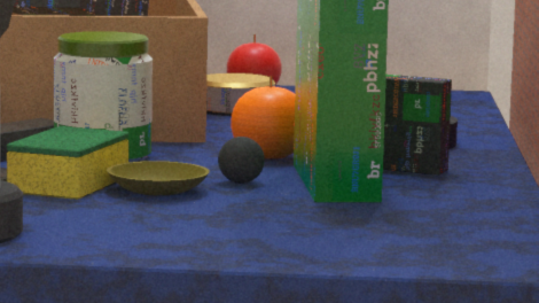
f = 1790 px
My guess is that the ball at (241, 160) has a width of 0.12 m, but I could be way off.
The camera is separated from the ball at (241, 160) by 1.5 m.
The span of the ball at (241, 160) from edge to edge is 0.04 m.
